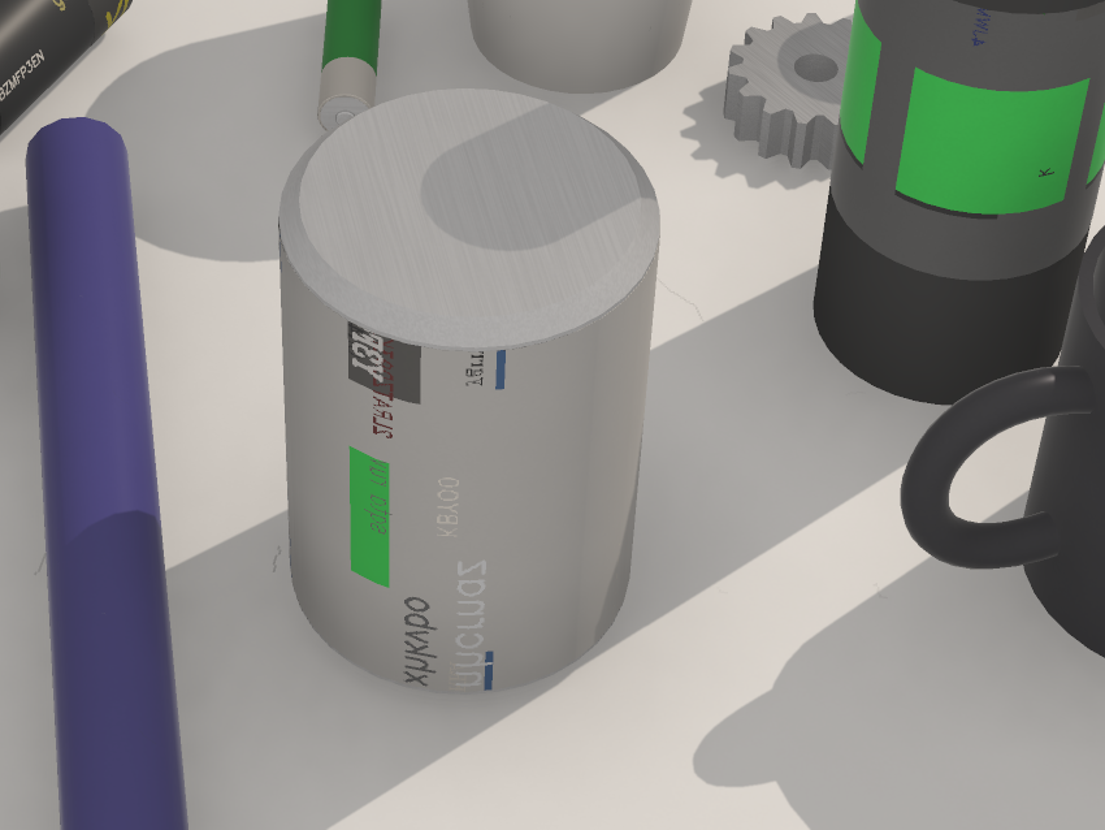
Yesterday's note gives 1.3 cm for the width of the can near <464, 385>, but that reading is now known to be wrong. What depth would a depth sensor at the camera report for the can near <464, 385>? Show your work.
Physical size ≈ 7.2 cm
Edges: (284, 391), (645, 391)
Apparent size = 645 - 284 = 361 px
Focal length ≈ 2940 px
Depth = focal length · physical size / apparent size = 2940 · 7.2 / 361 = 58.6 cm
